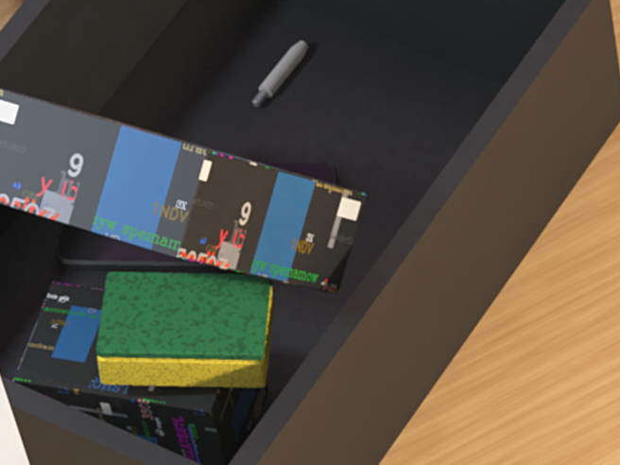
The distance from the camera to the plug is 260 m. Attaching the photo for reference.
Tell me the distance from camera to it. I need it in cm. Roughly 263 cm. The 260 m figure must have the wrong number or unit.
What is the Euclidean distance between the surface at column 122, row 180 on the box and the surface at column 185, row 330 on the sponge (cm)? My estimate is 13 cm.
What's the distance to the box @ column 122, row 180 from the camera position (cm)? About 229 cm.
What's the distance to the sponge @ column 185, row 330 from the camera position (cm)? It's 238 cm away.
